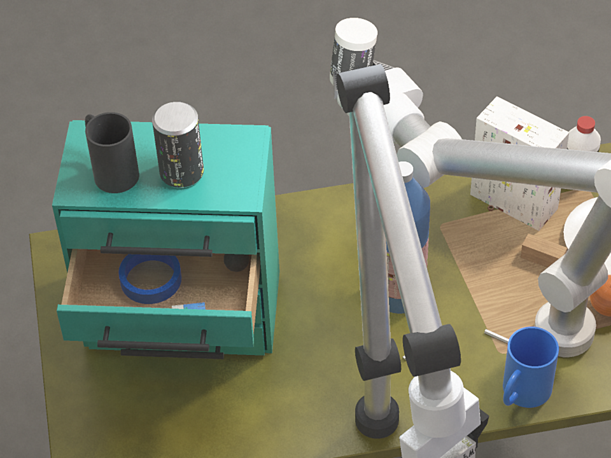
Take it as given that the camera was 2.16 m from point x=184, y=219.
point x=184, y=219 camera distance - 2.16 m
